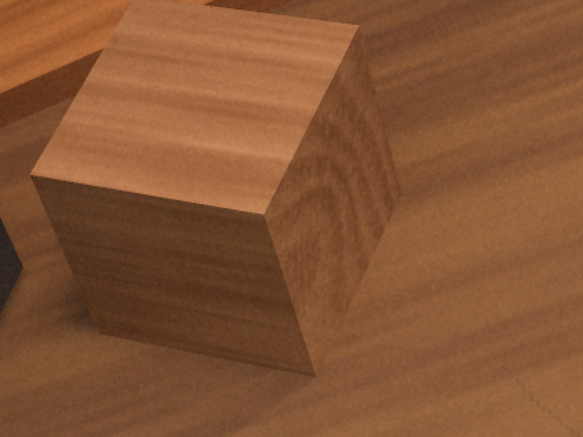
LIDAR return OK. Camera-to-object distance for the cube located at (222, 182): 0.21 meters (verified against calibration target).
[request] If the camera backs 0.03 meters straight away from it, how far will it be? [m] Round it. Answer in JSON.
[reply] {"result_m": 0.24}
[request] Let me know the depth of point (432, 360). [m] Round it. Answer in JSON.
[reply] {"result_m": 0.22}
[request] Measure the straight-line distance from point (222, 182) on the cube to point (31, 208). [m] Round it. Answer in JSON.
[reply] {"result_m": 0.04}
